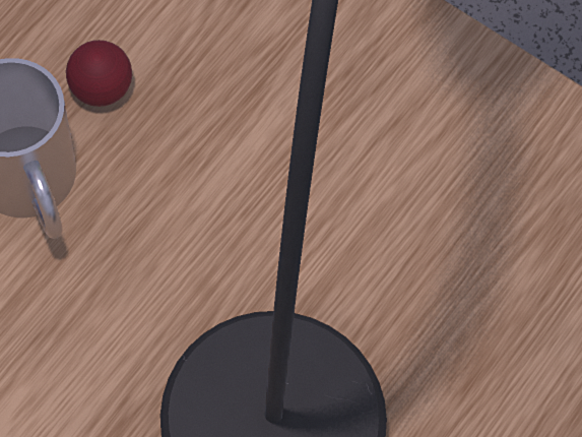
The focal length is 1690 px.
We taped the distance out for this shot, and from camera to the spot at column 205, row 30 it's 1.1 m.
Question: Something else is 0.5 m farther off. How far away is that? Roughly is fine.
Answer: That comes to 1.6 m.

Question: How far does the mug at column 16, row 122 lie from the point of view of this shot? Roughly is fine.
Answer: The depth is 1.06 m.

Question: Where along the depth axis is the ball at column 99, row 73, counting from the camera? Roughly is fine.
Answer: 1.04 m.

